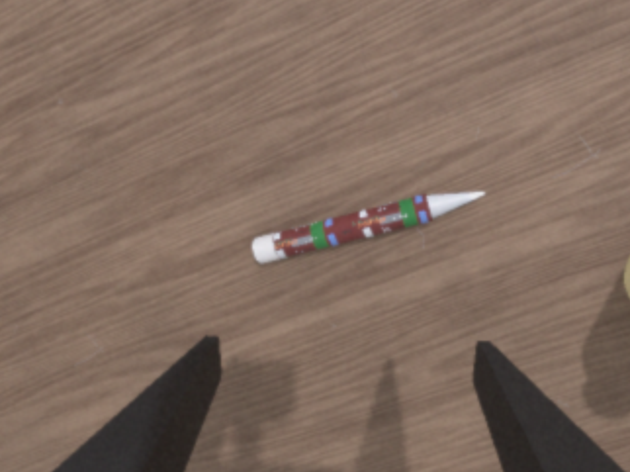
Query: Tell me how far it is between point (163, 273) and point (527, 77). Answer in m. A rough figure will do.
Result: 0.24
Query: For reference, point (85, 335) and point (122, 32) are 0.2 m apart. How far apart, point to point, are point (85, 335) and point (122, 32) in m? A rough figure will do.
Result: 0.2
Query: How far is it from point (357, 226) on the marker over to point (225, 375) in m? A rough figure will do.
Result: 0.14
